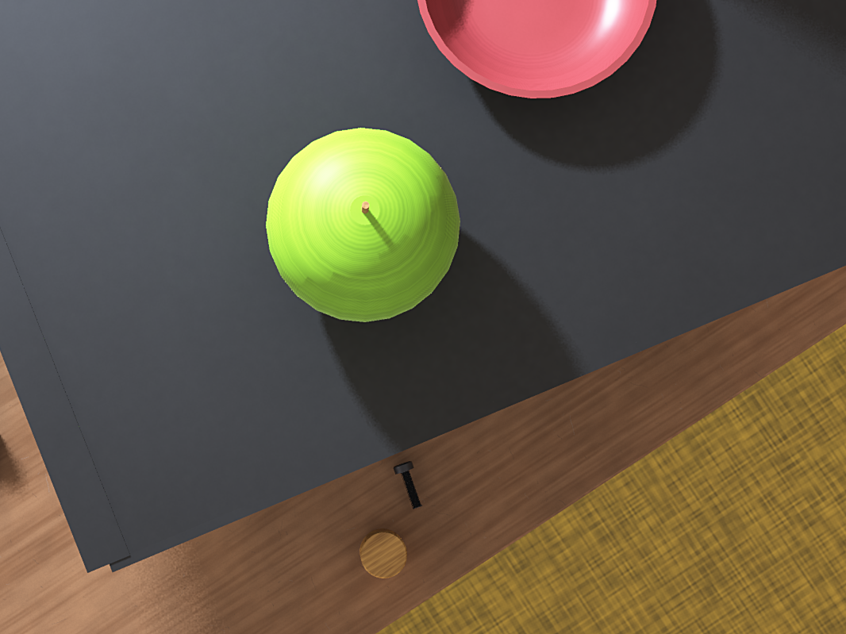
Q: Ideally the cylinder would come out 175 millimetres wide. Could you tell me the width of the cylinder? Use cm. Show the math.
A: Distance from the camera ≈ 96.5 cm
Edge pixels: (362, 563), (403, 543)
Size in pixels = √((403 - 362)² + (563 - 543)²) = 46 px
Focal length ≈ 1300 px
Physical size = distance from the camera × size in pixels / focal length = 96.5 × 46 / 1300 = 3.4 cm
